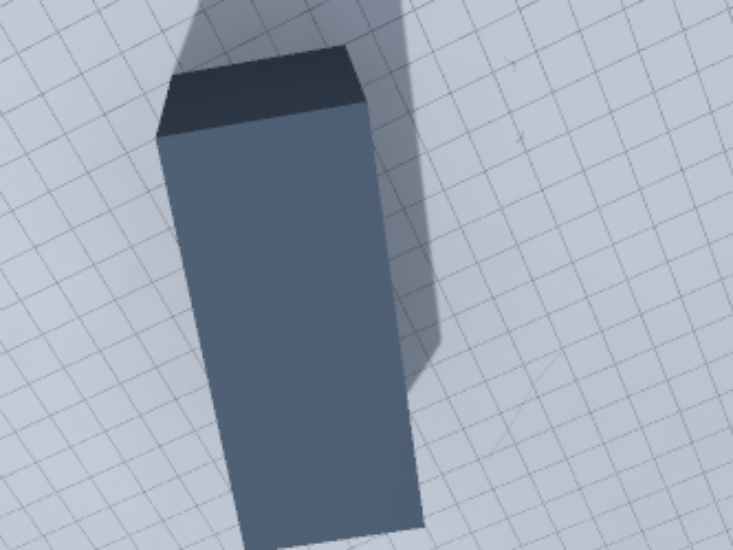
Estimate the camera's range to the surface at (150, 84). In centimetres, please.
21.6
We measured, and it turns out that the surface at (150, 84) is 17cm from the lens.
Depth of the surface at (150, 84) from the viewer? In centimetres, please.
17
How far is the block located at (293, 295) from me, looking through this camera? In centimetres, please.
14.8
